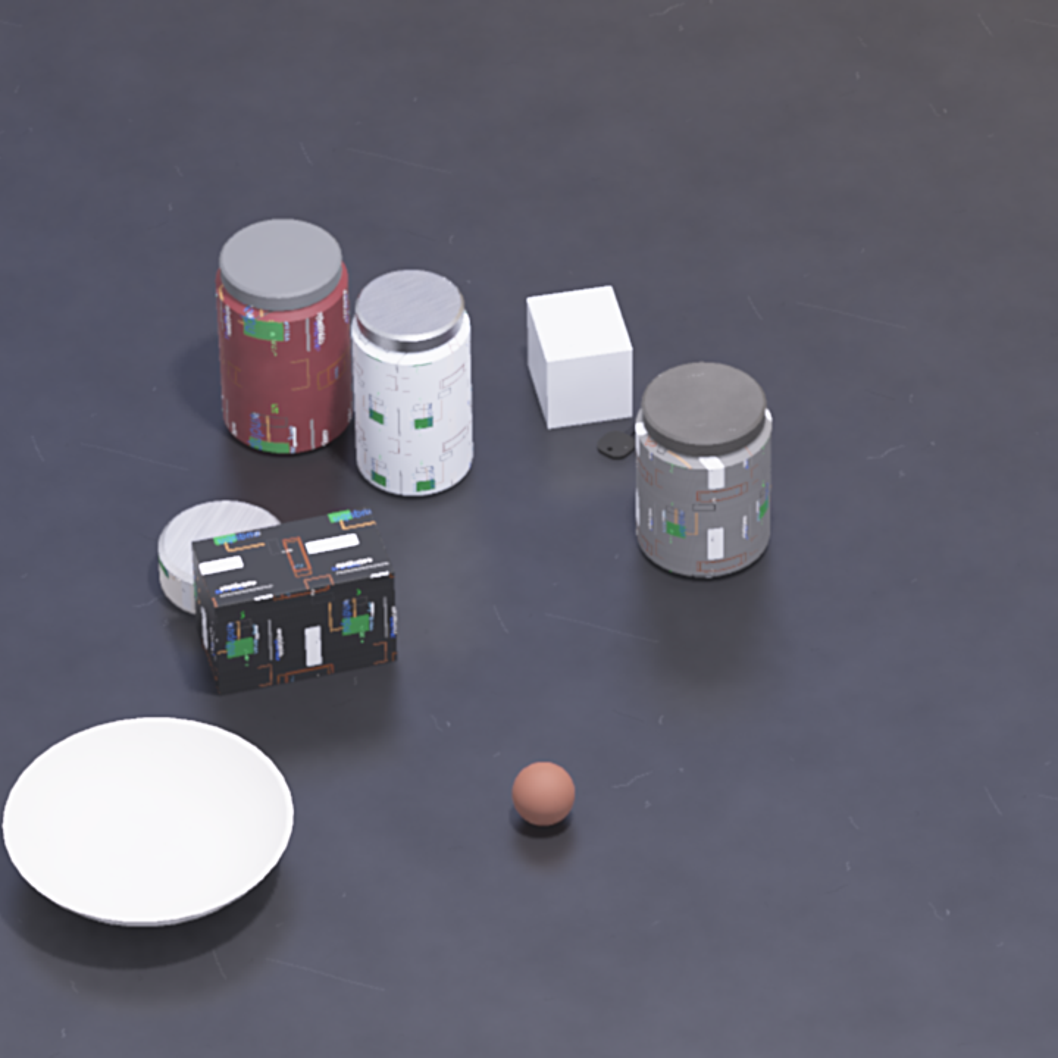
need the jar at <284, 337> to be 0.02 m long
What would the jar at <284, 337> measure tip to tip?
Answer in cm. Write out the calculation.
Distance ≈ 455.8 cm
Endpoints: (278, 219), (289, 451)
Apparent size = √((289 − 278)² + (451 − 219)²) = 232 px
Focal length ≈ 6810 px
Real size = distance × apparent size ÷ focal length = 455.8 × 232 ÷ 6810 = 15.5 cm
